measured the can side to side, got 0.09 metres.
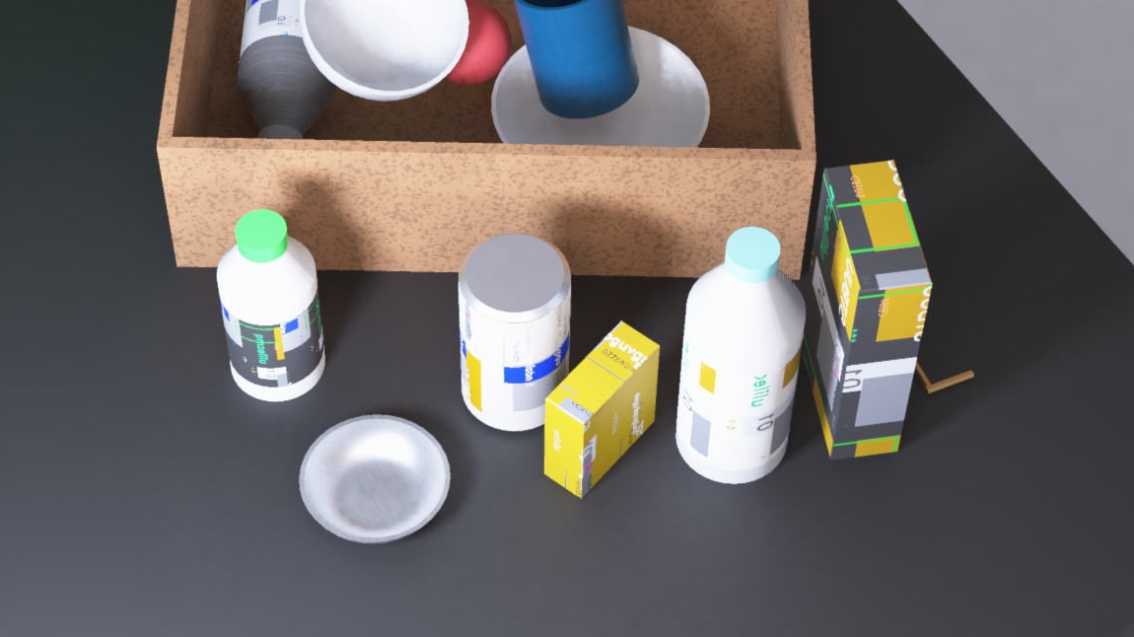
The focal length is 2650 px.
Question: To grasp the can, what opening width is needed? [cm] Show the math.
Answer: True span ≈ 9.0 cm (given)
Answer: 9.0 cm
